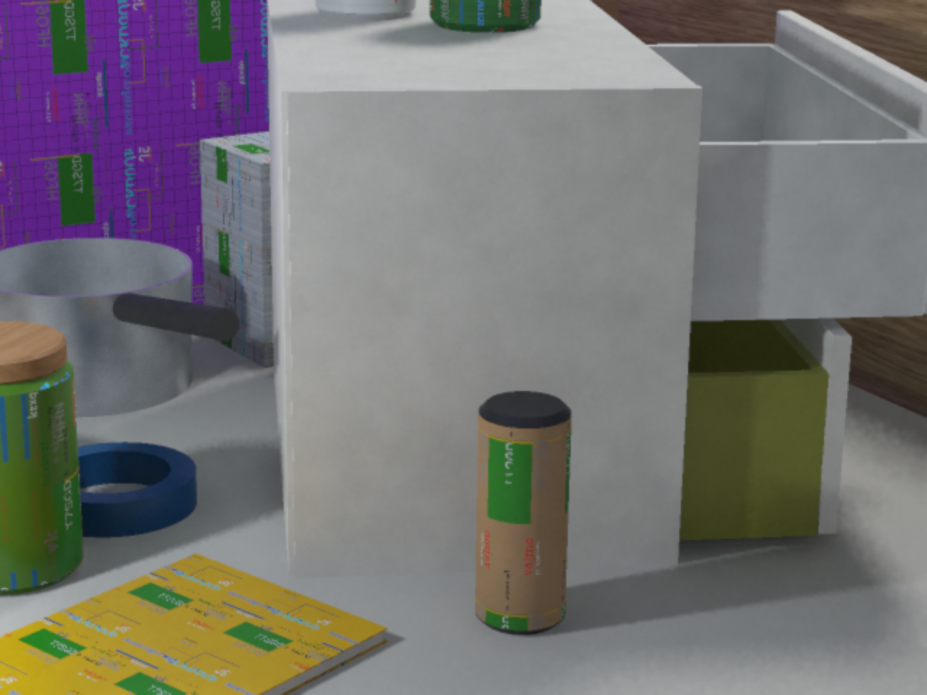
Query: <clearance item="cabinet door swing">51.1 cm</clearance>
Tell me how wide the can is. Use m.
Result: 0.051 meters wide.
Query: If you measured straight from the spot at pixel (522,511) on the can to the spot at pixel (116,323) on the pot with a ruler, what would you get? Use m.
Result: About 0.466 meters apart.
